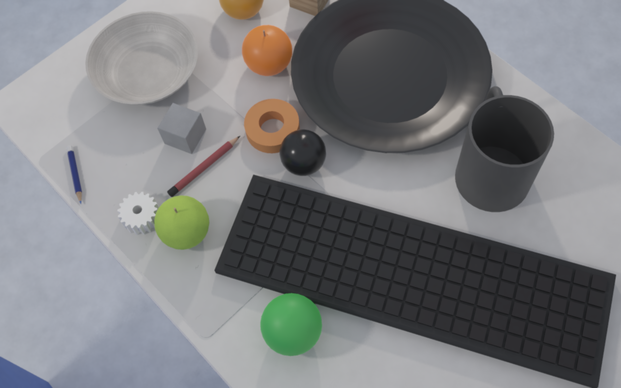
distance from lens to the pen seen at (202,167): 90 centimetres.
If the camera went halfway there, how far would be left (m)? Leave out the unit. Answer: 0.45
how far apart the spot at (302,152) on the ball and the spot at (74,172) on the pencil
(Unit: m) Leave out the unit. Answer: 0.293
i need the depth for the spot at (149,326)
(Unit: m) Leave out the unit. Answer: 1.744
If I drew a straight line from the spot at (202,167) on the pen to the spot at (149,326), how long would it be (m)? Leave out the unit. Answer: 0.949
